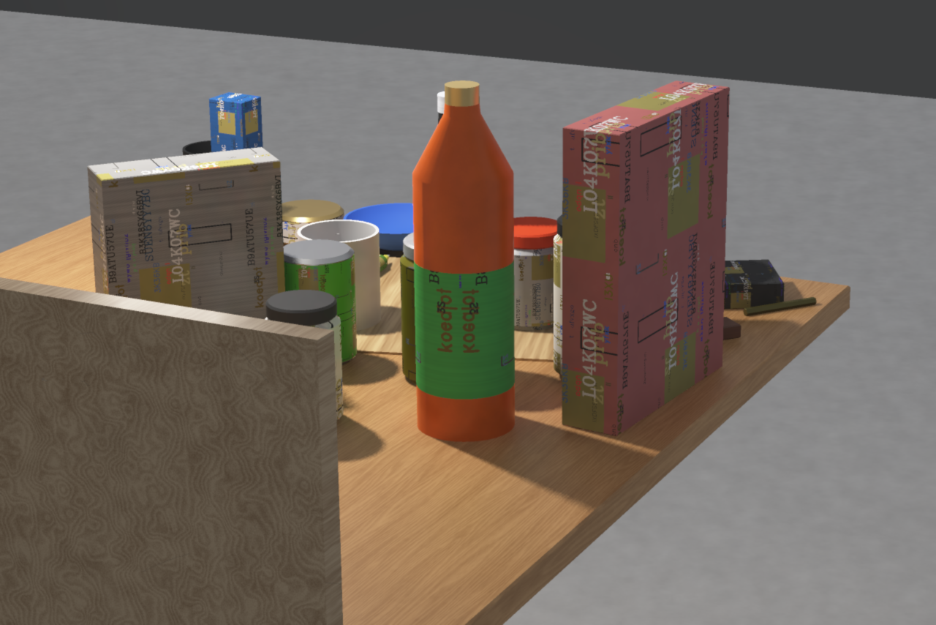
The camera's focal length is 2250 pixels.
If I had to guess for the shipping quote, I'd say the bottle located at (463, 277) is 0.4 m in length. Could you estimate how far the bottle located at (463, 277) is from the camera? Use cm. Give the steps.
Actual size ≈ 31.7 cm
Endpoints: (462, 80), (464, 441)
Size in the image = sqrt((464 - 462)^2 + (441 - 80)^2) = 361 px
Distance from the camera = focal length * actual size / size in the image = 2250 * 31.7 / 361 = 197.6 cm
